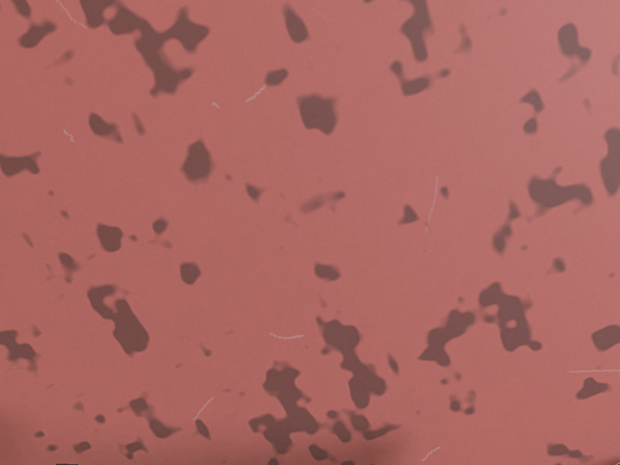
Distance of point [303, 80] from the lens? ~9.7 centimeters.
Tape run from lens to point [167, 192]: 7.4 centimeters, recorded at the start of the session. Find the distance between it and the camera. 7.4 centimeters.
